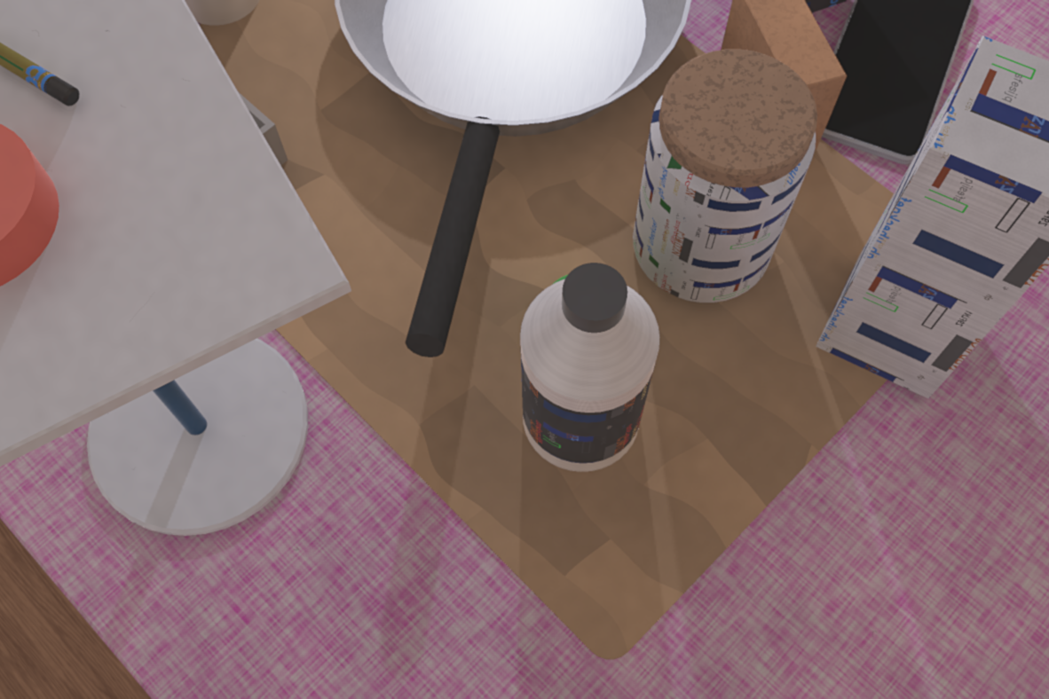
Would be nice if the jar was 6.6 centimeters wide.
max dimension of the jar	15.3 centimeters.
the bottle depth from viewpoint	50.2 centimeters.
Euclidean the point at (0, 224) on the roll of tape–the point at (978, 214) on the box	39.8 centimeters.
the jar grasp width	8.4 centimeters.
